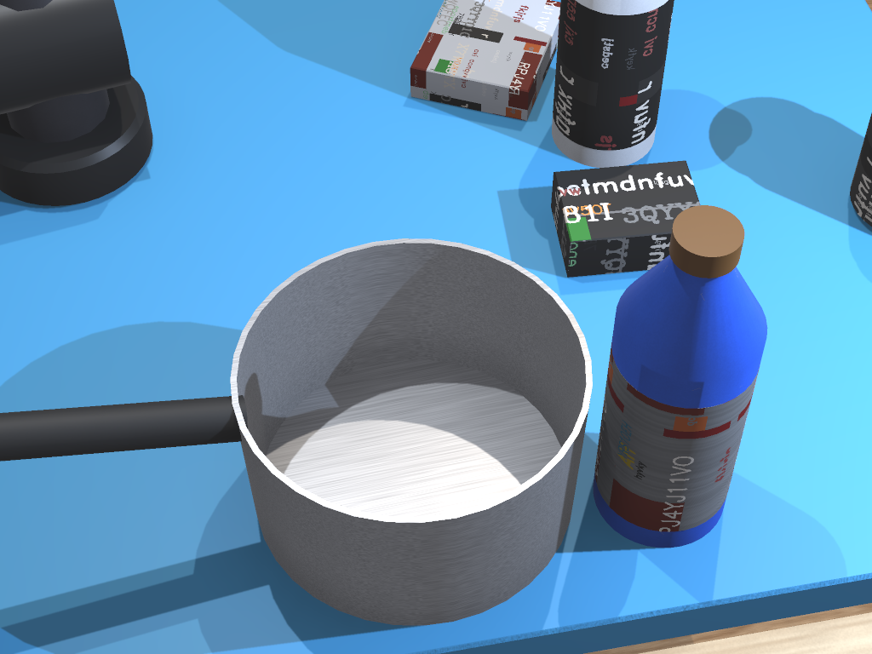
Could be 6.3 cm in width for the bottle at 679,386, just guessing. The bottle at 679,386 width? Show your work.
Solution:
Distance: about 68.8 cm
Edges: (610, 358), (752, 393)
Size in pixels = sqrt((752 - 610)^2 + (393 - 358)^2) = 146 px
Focal length: about 1530 px
Actual size = distance * size in pixels / focal length = 68.8 * 146 / 1530 = 6.6 cm
